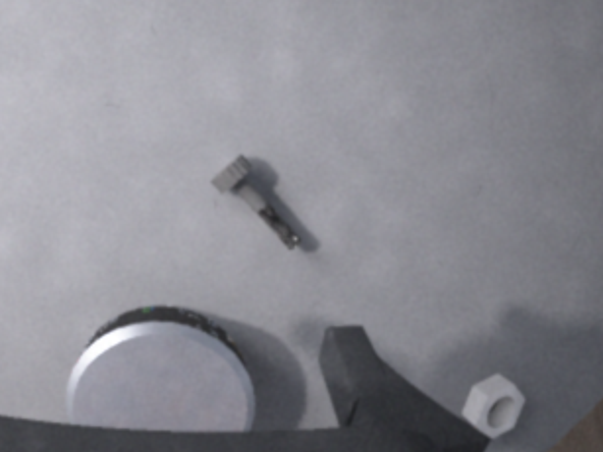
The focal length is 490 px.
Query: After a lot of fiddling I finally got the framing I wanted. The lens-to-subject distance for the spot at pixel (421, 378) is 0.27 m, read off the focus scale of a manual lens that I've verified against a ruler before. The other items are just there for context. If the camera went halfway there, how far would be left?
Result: 0.135 m
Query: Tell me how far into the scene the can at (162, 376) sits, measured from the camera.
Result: 0.197 m
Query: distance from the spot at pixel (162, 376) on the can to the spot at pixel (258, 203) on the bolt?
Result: 0.088 m
